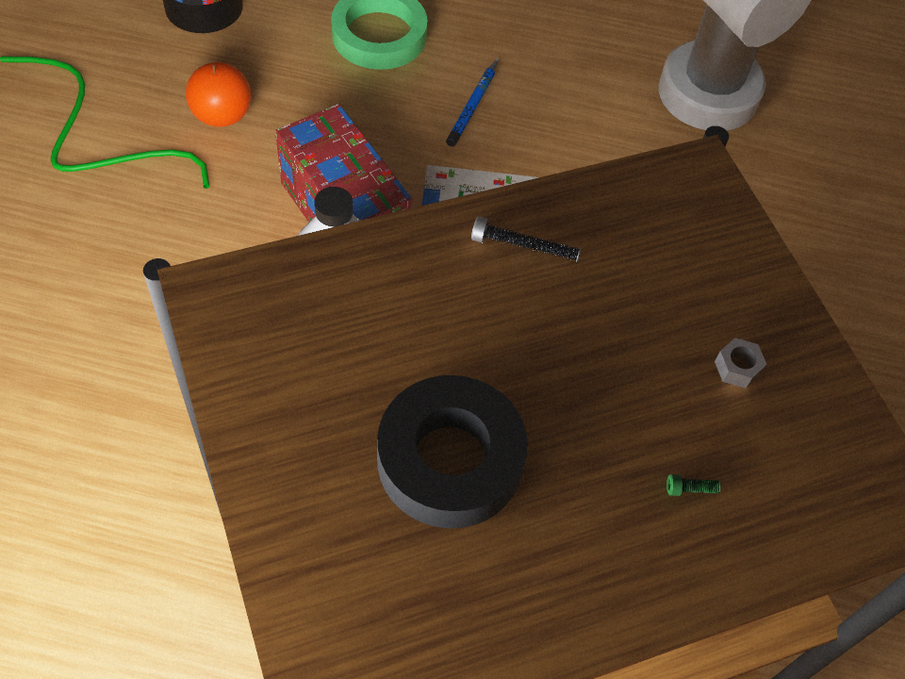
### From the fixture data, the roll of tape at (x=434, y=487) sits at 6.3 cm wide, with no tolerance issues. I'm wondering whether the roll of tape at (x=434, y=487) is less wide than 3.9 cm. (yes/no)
no

